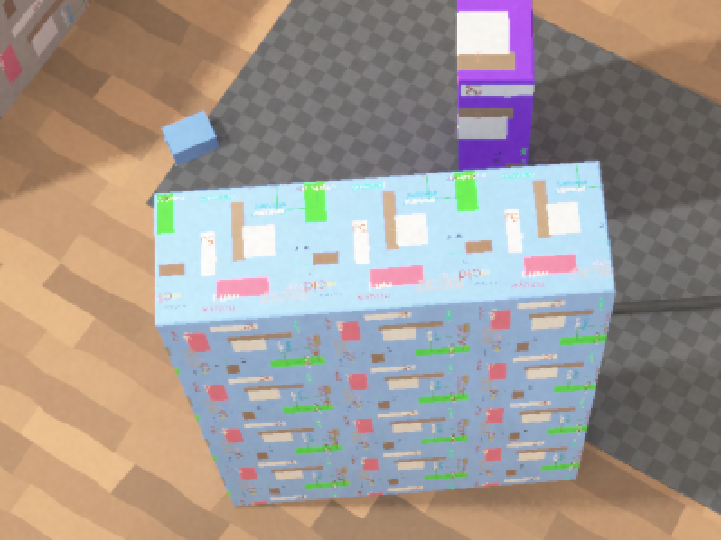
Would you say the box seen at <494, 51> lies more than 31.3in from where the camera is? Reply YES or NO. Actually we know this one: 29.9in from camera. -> NO
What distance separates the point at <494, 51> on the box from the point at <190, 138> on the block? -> approx. 8.7in
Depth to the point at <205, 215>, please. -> approx. 25.6in
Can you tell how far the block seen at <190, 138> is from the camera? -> approx. 36.3in
